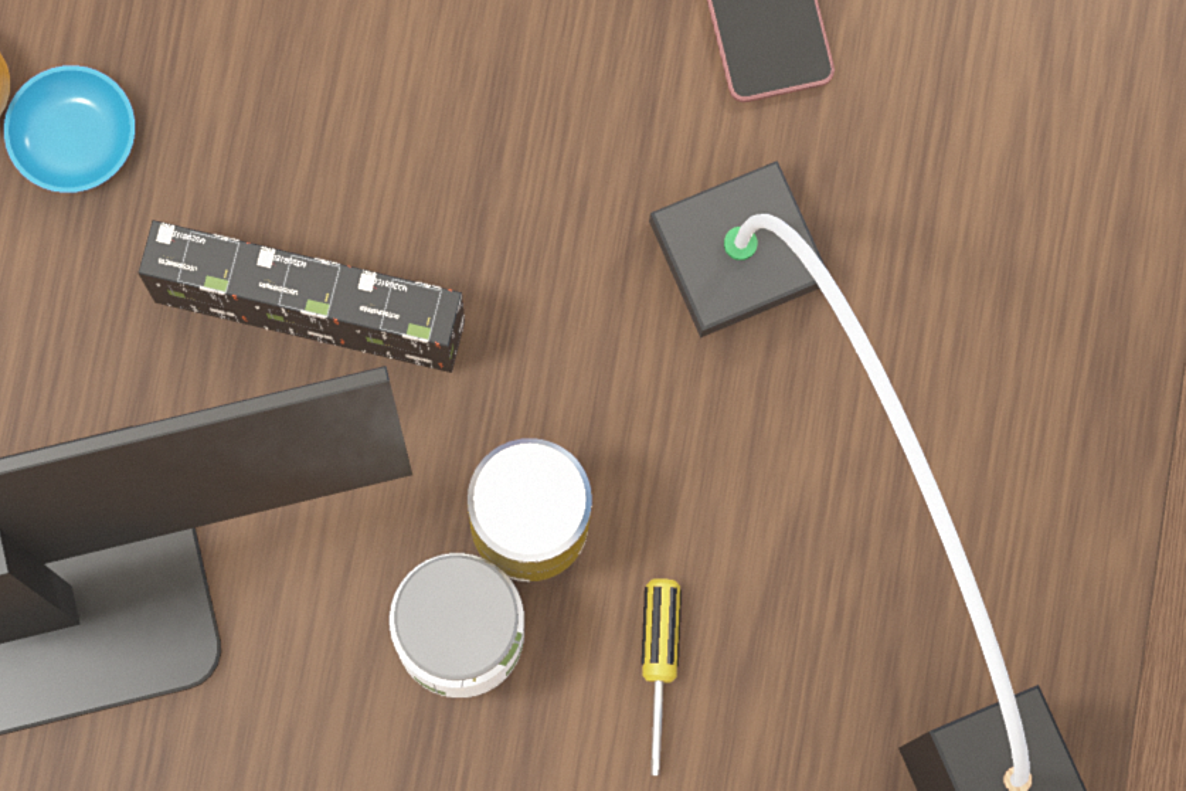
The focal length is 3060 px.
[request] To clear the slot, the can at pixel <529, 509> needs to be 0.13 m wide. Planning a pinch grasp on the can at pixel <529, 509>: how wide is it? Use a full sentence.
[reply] In reality, the can at pixel <529, 509> is 0.07 m wide.
